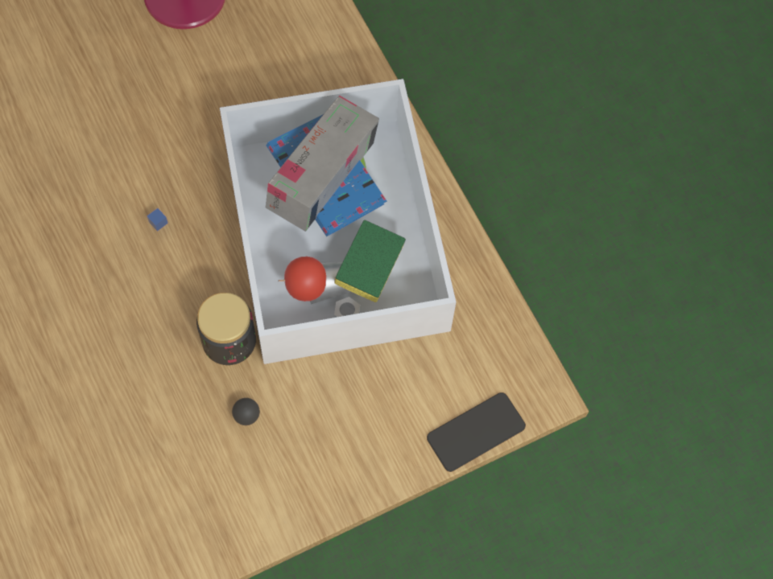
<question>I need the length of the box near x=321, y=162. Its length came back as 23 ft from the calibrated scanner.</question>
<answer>23 ft can't be right. It looks like about 0.7 ft.</answer>
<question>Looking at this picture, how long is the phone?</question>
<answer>0.5 ft</answer>
